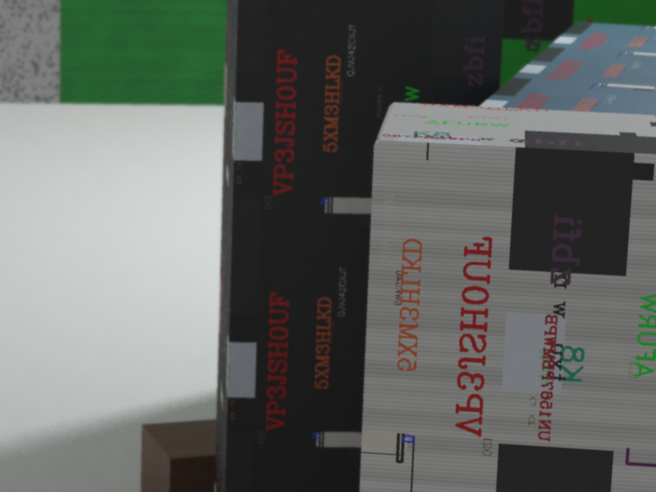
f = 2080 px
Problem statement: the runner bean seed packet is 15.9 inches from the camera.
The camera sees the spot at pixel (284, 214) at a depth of 21.2 inches.
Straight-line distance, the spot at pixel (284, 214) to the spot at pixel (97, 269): 16.6 inches.
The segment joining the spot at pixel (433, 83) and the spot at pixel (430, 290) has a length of 8 inches.
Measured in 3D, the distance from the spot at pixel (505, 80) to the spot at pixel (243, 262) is 9.3 inches.
